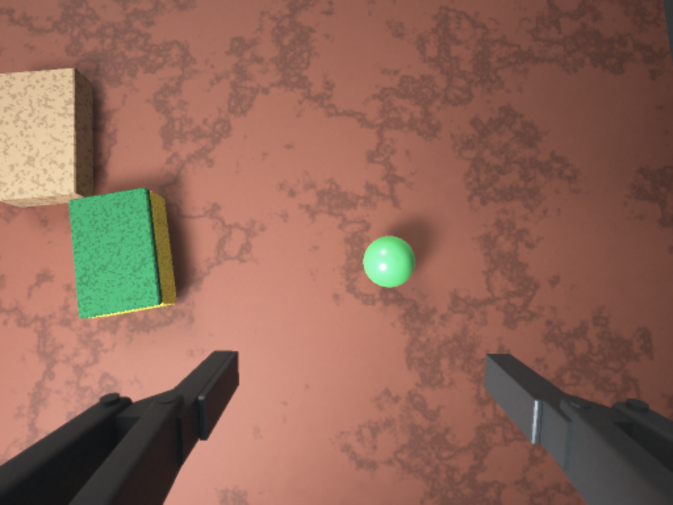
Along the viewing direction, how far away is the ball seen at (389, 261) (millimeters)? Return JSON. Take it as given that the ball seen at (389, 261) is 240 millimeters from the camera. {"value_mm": 240}
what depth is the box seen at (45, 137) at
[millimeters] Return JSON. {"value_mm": 264}
